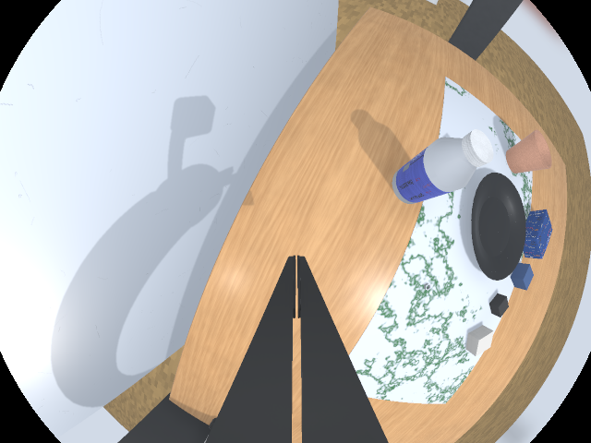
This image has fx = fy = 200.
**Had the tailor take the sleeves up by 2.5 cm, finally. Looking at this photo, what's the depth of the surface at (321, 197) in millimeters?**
274

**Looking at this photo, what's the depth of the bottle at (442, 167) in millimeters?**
146

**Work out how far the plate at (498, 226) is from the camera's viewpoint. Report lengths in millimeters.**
235

